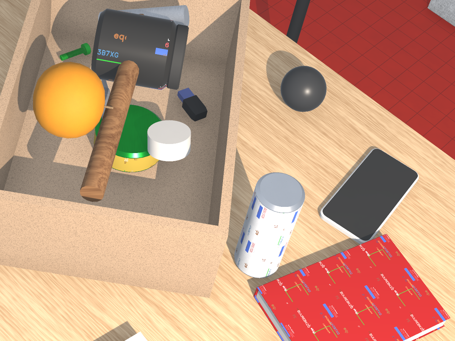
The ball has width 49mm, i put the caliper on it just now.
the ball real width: 49mm
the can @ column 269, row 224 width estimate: 43mm
